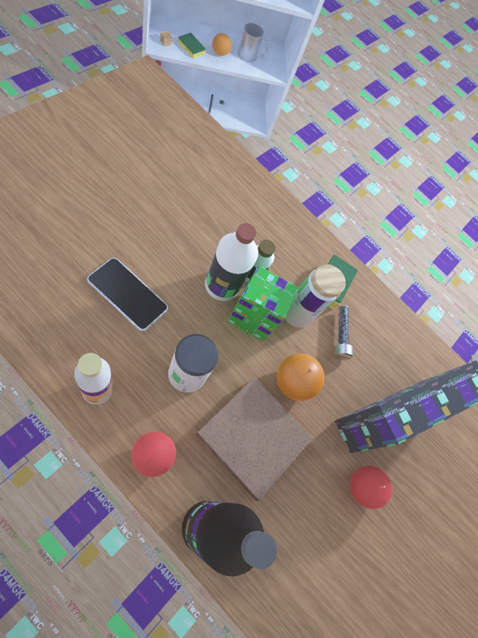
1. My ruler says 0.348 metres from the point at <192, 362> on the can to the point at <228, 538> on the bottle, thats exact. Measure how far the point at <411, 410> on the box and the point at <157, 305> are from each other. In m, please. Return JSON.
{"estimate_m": 0.638}
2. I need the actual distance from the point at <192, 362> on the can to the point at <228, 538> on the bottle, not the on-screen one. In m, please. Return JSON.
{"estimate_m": 0.348}
